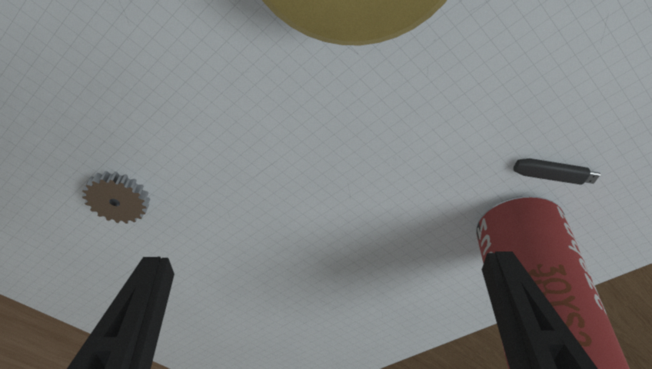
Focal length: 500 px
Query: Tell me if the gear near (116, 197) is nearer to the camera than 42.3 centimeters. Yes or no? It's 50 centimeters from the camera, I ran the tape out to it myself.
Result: no
